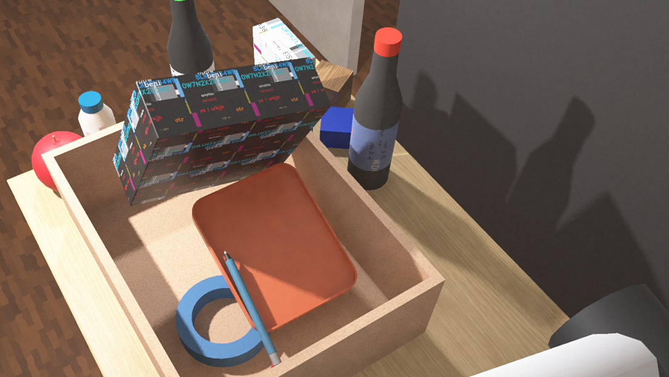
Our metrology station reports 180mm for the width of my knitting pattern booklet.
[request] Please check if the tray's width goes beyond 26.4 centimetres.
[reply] No
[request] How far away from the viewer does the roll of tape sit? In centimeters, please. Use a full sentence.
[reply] Relative to the camera, the roll of tape sits at a depth of 71.9 centimetres.
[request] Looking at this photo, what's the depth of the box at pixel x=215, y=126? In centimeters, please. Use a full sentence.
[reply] The distance between the lens and the box at pixel x=215, y=126 is 59 centimetres.
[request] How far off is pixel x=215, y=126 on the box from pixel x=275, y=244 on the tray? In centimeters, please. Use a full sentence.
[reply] The 3D distance between pixel x=275, y=244 on the tray and pixel x=215, y=126 on the box comes to 19.2 centimetres.
